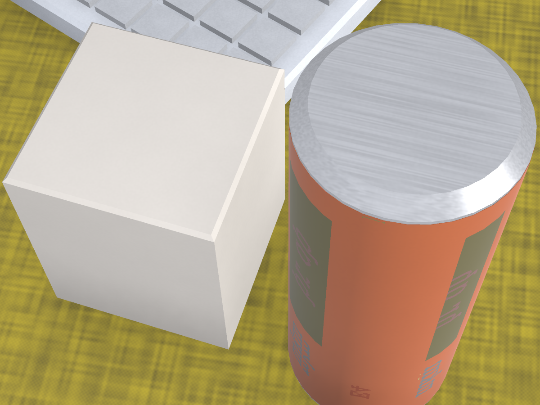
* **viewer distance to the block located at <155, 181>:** 26.1 cm
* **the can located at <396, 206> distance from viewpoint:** 19 cm
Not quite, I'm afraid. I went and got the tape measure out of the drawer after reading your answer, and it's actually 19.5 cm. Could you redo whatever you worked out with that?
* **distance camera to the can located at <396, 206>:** 19.5 cm
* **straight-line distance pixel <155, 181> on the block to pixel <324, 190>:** 8 cm
